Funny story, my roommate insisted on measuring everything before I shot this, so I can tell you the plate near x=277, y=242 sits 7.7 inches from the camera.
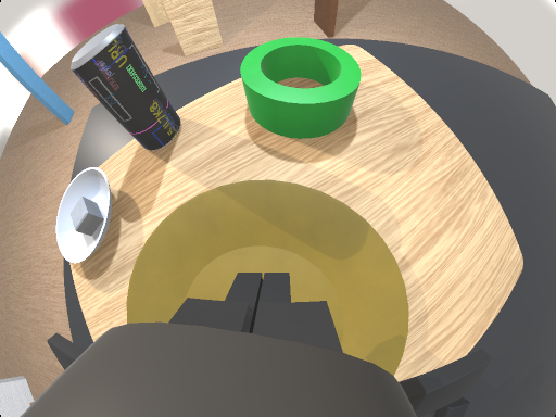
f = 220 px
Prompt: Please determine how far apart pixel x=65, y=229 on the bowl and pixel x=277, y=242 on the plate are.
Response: 11.8 inches

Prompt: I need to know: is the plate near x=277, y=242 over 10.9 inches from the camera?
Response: No.

